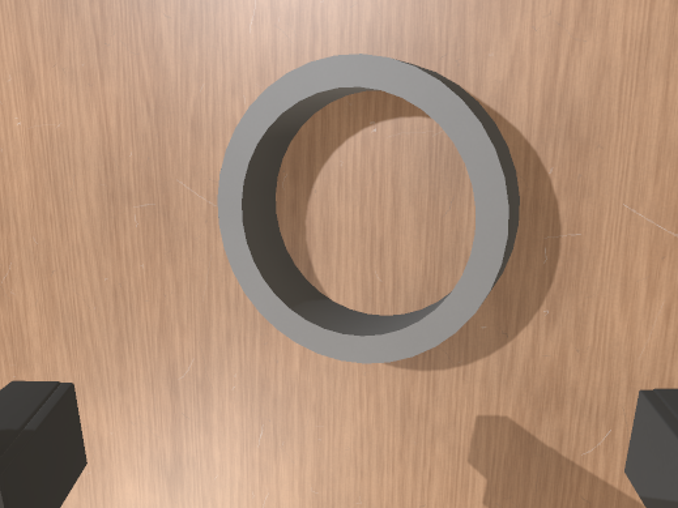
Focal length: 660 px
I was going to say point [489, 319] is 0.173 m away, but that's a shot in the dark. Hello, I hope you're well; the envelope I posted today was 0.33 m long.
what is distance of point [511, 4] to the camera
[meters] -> 0.194 m from the camera.
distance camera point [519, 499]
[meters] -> That's 0.222 m.
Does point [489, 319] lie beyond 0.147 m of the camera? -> yes
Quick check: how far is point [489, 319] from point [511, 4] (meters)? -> The distance is about 0.096 m.
